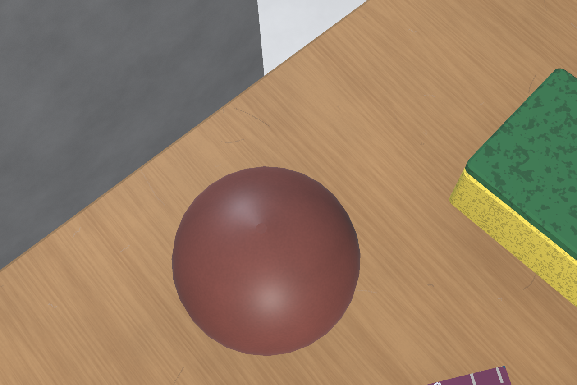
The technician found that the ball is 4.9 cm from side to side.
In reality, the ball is 4.9 cm wide.
